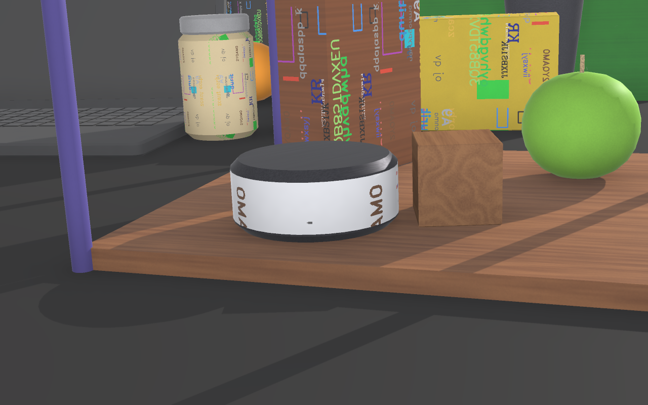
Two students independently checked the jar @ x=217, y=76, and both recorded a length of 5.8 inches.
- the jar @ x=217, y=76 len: 5.8 inches
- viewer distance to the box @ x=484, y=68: 40.6 inches
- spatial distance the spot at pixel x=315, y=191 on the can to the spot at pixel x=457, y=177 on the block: 3.9 inches
